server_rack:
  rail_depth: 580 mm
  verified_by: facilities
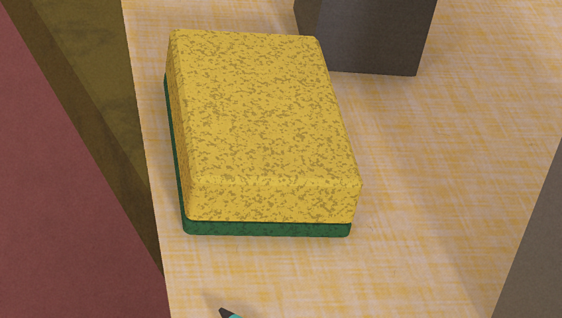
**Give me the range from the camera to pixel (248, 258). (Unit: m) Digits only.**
0.426

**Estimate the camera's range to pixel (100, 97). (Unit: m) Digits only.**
0.485

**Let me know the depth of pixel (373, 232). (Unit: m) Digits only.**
0.448

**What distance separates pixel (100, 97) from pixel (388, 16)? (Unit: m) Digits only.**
0.124

